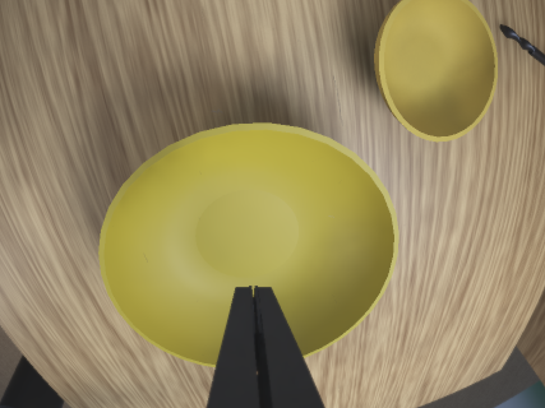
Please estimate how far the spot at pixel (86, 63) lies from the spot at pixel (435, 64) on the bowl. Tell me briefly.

My estimate is 20.9 cm.

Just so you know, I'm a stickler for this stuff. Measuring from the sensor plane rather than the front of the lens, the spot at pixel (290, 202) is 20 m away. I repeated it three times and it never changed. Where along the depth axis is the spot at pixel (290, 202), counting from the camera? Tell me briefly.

It looks closer to 20.2 cm, so I'd double-check that 20 m.

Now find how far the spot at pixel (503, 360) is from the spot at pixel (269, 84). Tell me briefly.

Roughly 53.1 cm in a straight line.

